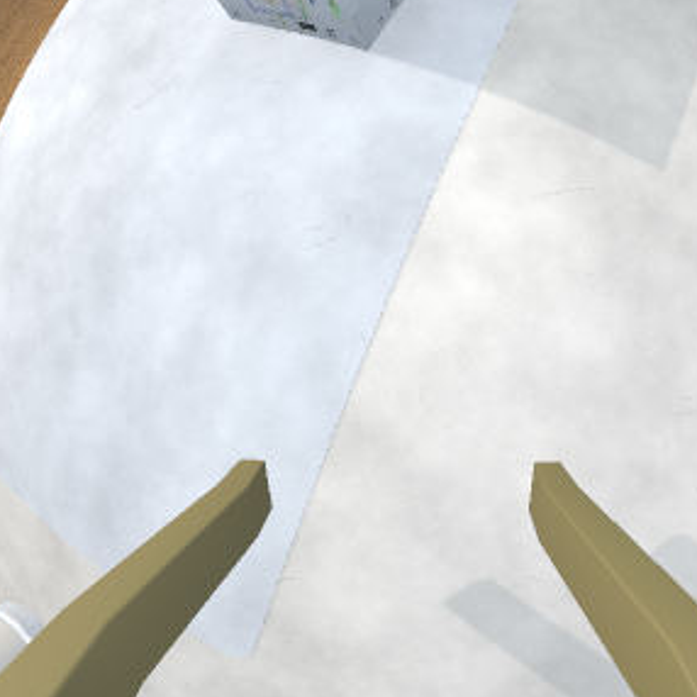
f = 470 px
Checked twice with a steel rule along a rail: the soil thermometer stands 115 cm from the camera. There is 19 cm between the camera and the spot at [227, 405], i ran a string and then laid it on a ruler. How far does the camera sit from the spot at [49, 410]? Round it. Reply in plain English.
The camera is 22 cm from the spot at [49, 410].
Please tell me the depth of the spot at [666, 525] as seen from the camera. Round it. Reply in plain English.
The depth is 14 cm.
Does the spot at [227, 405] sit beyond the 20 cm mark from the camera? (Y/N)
N
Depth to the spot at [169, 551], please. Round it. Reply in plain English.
10 cm from the camera.
